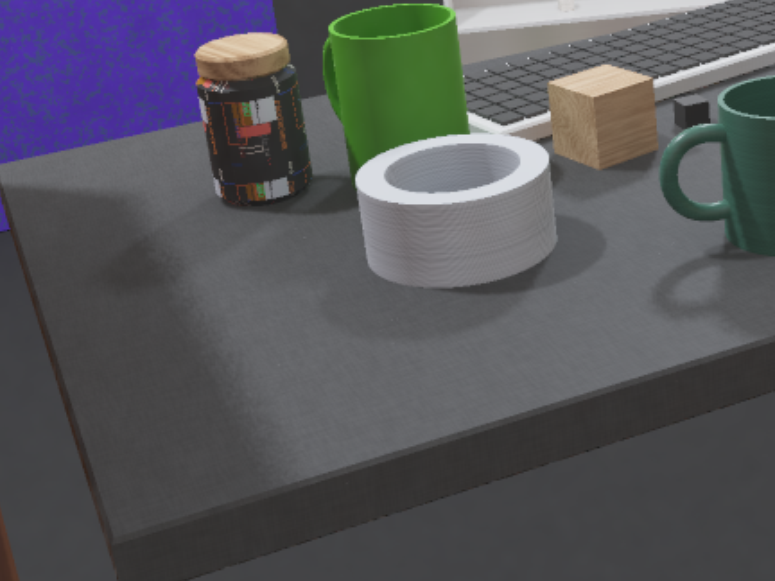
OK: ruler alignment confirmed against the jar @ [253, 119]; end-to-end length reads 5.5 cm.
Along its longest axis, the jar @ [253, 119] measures 5.5 cm.
